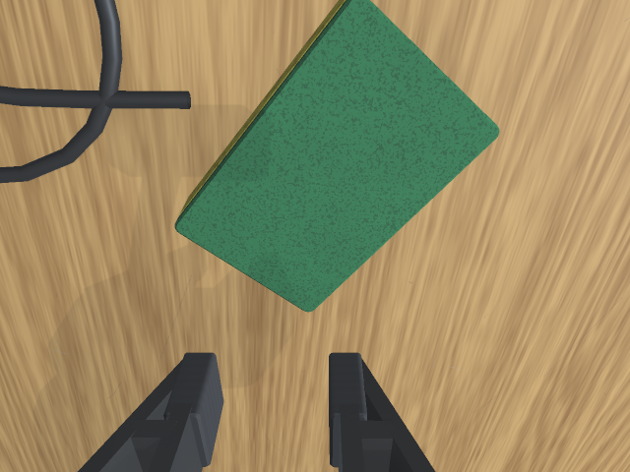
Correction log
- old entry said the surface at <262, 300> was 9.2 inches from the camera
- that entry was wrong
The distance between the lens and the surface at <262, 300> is 9.5 inches.
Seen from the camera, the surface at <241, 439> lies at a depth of 11.8 inches.
